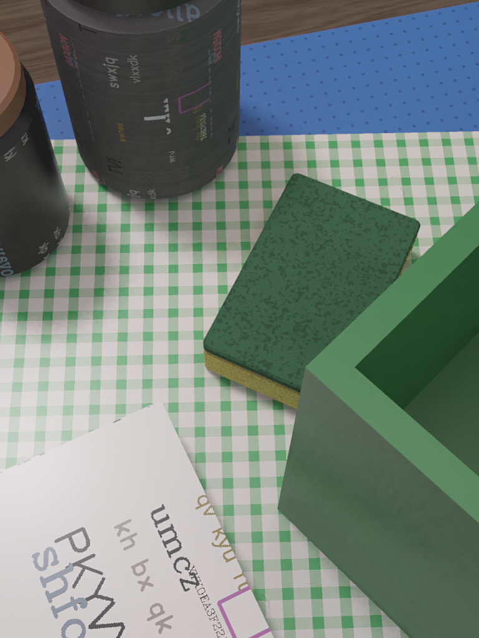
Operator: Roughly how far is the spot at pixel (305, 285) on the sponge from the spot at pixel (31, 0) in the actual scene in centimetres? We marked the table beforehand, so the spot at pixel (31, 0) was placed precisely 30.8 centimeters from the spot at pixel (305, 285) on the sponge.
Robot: 30.8 centimeters
